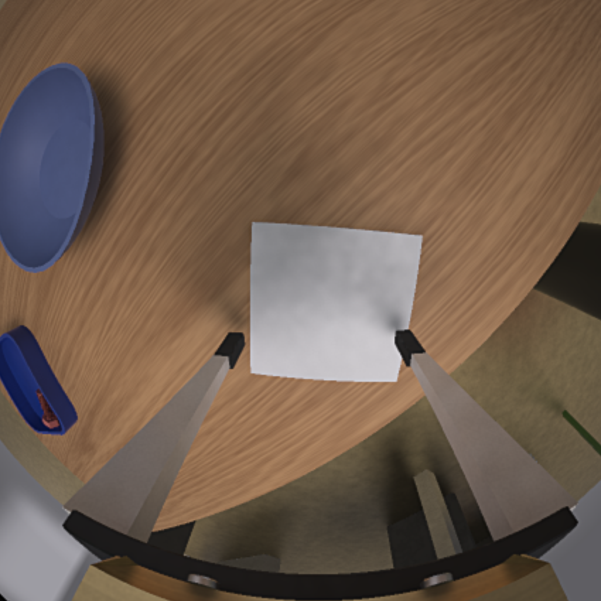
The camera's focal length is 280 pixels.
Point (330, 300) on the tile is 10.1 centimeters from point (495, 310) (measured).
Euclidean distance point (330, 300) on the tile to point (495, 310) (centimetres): 10.1
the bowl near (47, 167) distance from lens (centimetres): 12.4
